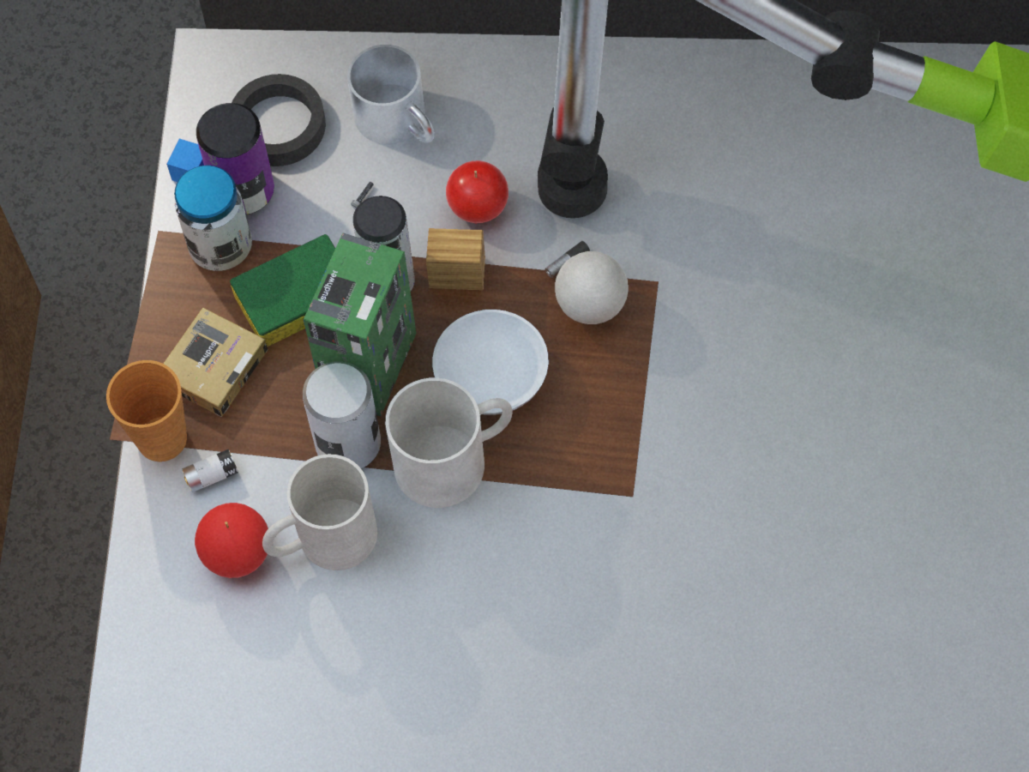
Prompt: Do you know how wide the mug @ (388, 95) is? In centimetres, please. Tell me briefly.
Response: About 8 cm.

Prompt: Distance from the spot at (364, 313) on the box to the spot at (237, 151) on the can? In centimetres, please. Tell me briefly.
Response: About 26 cm apart.

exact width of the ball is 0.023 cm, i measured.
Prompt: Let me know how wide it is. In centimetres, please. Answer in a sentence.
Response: It looks closer to 7 cm, so I'd double-check that 0.023 cm.

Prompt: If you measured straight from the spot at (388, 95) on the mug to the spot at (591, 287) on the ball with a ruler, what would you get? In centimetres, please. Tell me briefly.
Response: Straight line: 36 cm.

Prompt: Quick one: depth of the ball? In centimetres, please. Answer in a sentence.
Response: The camera is 225 cm from the ball.

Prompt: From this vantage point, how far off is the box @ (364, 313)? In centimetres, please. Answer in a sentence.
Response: The box @ (364, 313) sits about 213 cm away.

